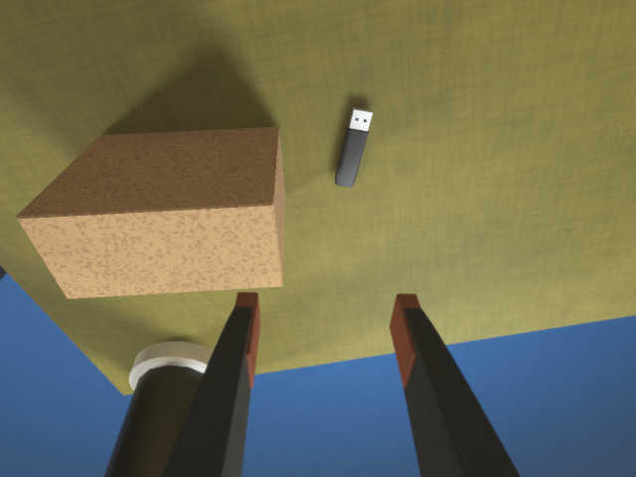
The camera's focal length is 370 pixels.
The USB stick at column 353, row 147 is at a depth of 23.7 cm.
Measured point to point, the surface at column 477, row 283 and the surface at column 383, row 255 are 9.5 cm apart.
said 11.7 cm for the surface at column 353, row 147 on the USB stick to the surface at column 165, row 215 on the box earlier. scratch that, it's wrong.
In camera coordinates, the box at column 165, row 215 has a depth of 16.2 cm.
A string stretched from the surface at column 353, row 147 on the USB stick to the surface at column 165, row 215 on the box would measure 12.5 cm.
